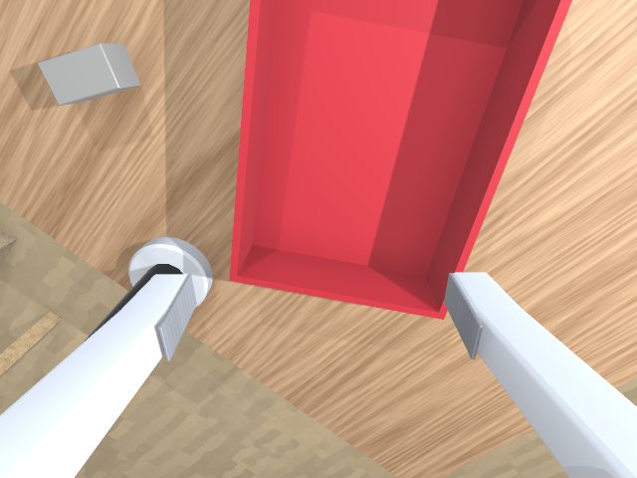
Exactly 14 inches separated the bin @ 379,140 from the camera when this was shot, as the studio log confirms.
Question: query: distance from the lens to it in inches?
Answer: 14 inches, going by the figure you gave.

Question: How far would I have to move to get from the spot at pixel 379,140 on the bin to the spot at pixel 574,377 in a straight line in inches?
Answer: It comes to 12.2 inches.

